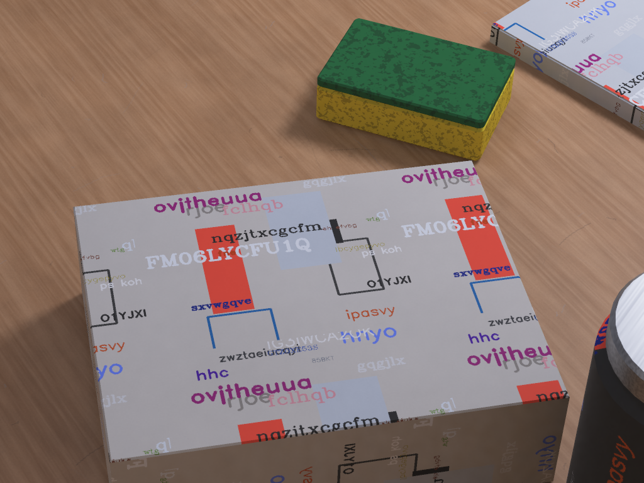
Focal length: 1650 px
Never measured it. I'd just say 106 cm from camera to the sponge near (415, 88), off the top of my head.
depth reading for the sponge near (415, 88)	94 cm.
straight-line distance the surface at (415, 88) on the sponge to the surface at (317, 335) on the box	23 cm.
